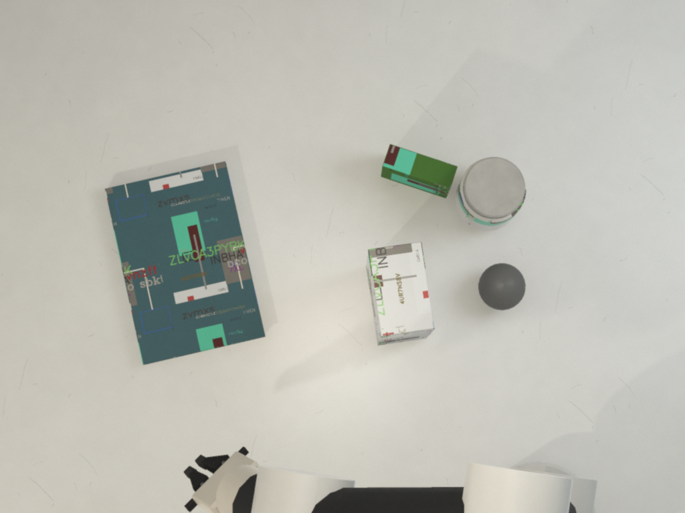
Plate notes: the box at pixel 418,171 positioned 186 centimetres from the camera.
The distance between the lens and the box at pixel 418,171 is 186 centimetres.
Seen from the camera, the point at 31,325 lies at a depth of 191 centimetres.
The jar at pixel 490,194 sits 182 centimetres from the camera.
